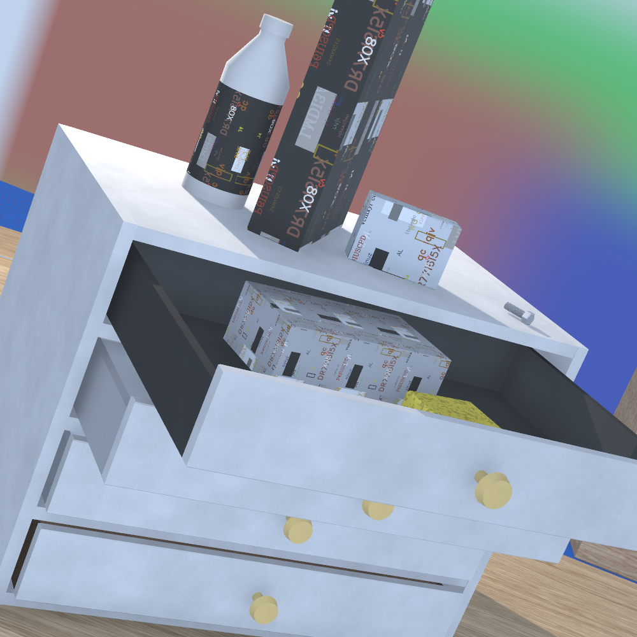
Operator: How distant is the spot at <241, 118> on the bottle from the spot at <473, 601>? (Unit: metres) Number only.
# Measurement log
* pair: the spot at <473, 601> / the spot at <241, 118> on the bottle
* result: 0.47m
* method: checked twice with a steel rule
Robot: 0.47
